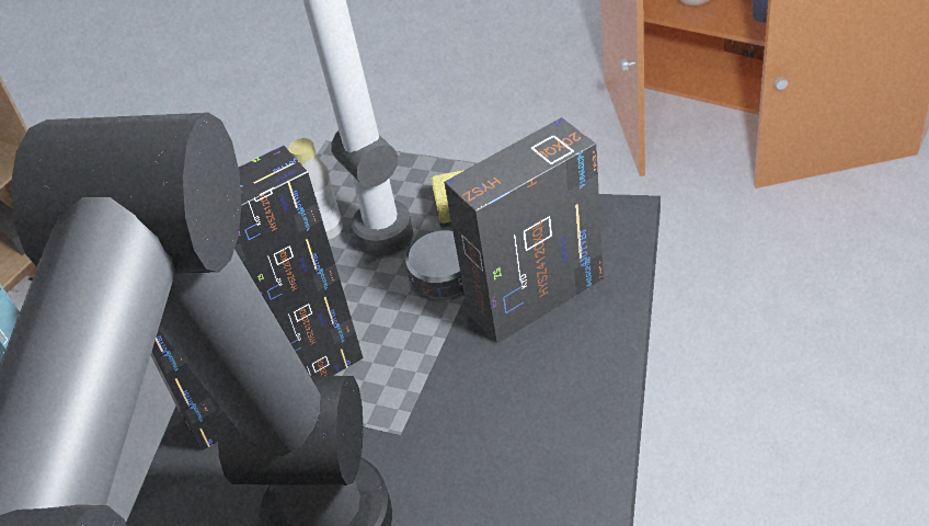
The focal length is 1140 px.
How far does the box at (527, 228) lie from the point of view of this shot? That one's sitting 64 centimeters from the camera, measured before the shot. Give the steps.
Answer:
Distance from the camera = 64.0 cm, as given
So the depth is 64.0 cm.
